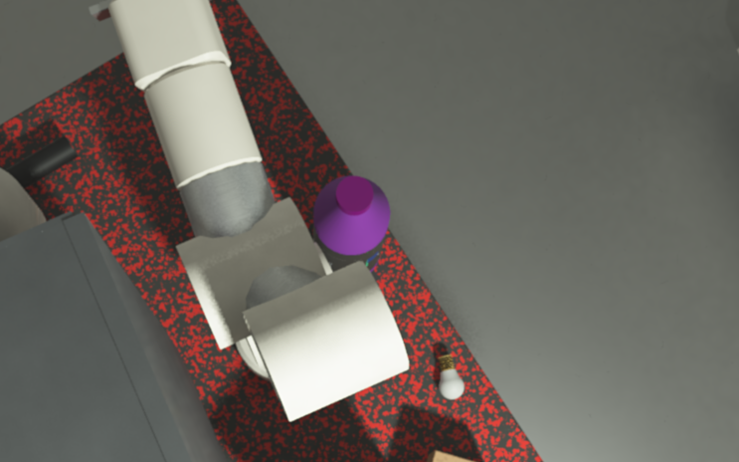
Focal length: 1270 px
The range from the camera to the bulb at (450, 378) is 117.7 cm.
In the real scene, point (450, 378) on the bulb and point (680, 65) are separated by 110.2 cm, point to point.
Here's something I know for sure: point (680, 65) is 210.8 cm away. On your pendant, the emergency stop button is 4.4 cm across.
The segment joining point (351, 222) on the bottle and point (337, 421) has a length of 22.8 cm.
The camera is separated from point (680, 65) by 210.8 cm.
